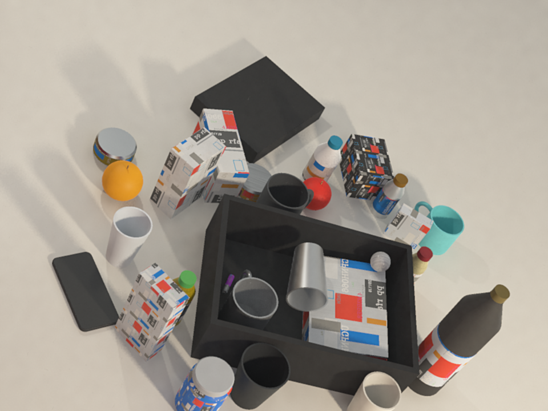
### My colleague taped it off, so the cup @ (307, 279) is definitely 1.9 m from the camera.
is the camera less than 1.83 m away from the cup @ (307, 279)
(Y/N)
N.

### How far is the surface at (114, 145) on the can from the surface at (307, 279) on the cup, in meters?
It comes to 0.52 m.

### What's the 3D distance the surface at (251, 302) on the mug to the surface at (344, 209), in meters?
0.4 m

